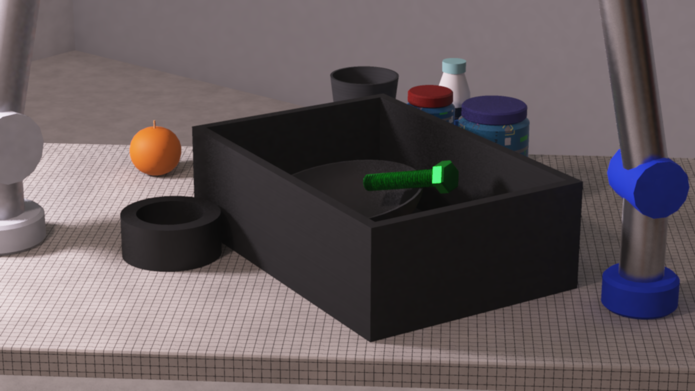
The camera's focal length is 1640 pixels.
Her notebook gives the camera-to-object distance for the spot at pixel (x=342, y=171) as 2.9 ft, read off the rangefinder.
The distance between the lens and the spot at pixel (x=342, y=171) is 2.9 ft.
